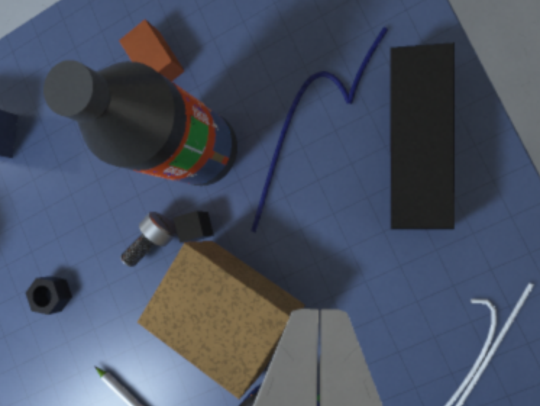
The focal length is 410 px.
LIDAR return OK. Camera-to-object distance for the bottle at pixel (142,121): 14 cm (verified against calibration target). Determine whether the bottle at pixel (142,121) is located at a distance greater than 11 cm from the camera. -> Yes.
